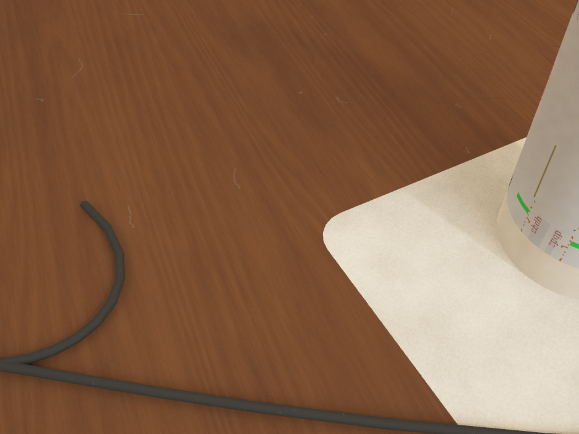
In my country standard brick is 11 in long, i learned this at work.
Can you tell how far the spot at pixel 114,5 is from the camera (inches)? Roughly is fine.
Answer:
13
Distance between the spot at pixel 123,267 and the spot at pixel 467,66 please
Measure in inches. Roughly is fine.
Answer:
7
